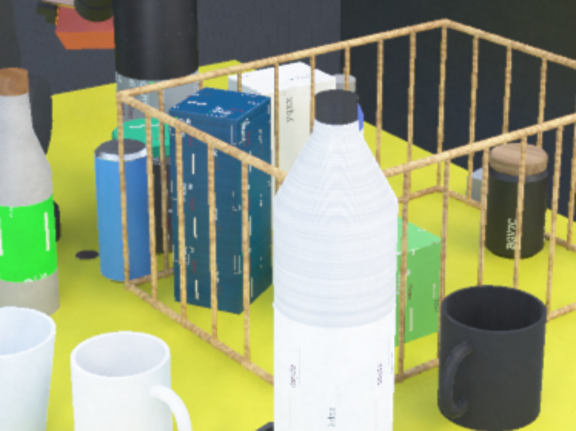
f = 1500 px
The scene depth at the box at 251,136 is 1367 millimeters.
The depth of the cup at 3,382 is 1162 millimeters.
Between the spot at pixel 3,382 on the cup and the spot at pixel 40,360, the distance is 32 millimeters.
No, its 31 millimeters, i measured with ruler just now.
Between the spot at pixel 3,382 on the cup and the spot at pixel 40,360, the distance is 31 millimeters.
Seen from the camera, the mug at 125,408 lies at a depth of 1082 millimeters.
